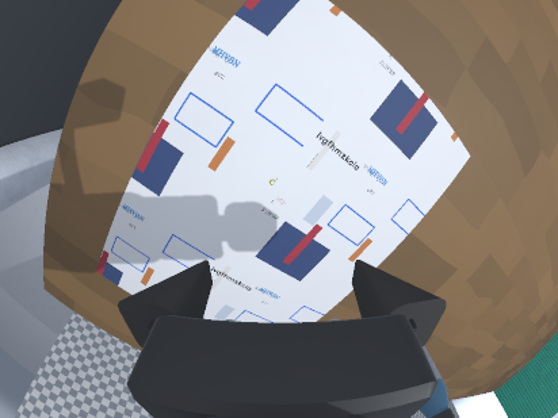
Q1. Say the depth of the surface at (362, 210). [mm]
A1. 183

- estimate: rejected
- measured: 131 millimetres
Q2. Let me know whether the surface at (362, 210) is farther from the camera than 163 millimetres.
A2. Nope

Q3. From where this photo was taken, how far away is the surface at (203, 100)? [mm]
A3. 103

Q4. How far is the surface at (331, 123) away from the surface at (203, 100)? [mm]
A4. 60

